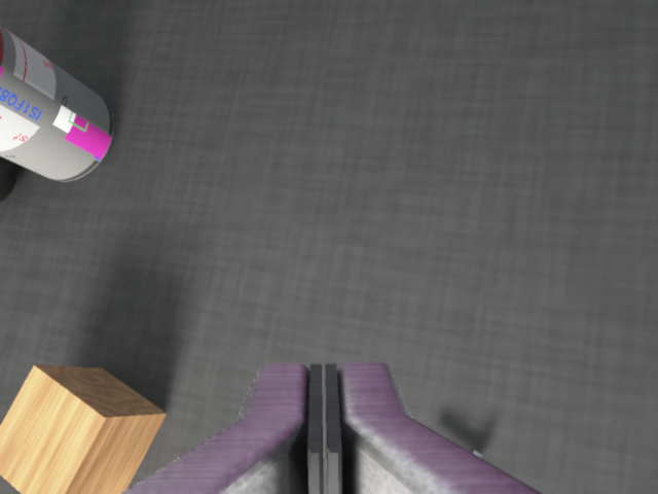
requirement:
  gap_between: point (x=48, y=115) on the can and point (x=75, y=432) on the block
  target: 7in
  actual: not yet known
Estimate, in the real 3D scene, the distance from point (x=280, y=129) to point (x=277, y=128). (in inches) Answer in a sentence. It's about 0.1in.
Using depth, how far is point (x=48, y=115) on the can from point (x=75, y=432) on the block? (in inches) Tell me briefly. About 7.1in.
